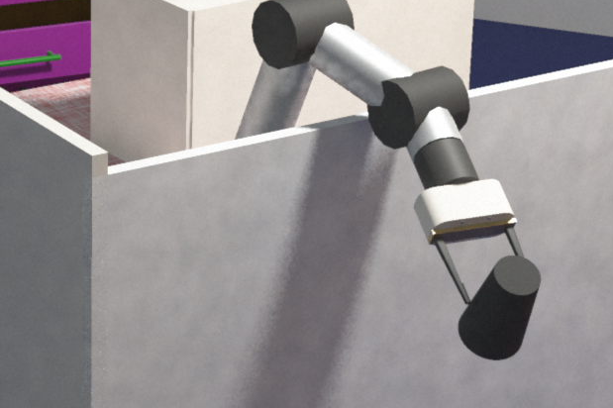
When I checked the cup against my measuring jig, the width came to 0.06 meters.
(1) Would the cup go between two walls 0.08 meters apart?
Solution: Yes
